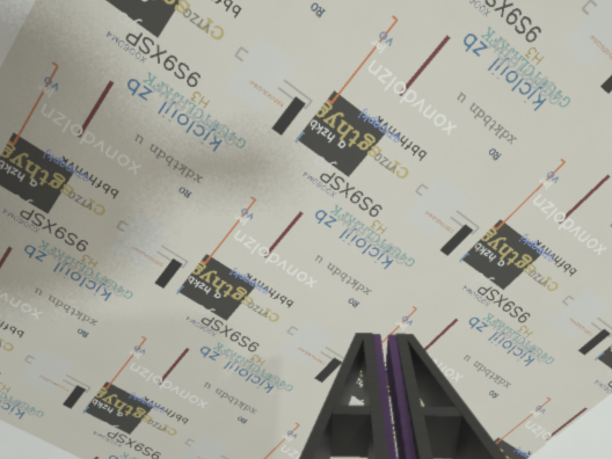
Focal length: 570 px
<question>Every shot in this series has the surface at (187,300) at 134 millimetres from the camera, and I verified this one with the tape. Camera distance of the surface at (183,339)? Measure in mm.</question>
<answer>approximately 139 millimetres</answer>
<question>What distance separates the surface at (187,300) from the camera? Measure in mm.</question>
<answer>134 millimetres</answer>
